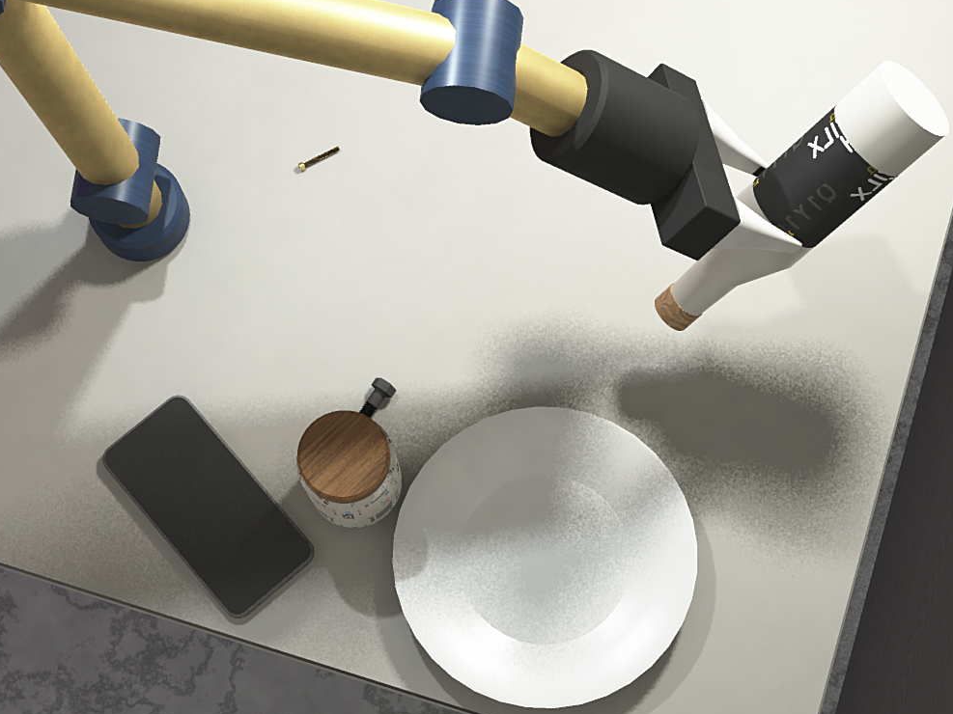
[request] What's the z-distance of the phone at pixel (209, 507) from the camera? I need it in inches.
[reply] That's 48.4 inches.
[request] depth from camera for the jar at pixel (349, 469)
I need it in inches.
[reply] Its depth is about 45.2 inches.
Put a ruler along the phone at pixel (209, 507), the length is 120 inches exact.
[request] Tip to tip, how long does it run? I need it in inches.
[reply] It looks closer to 6.2 inches, so I'd double-check that 120 inches.
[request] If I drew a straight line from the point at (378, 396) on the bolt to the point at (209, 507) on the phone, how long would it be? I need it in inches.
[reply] About 5.7 inches, straight-line.
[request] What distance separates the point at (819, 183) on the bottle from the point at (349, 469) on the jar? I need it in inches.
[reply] 14.1 inches or so.
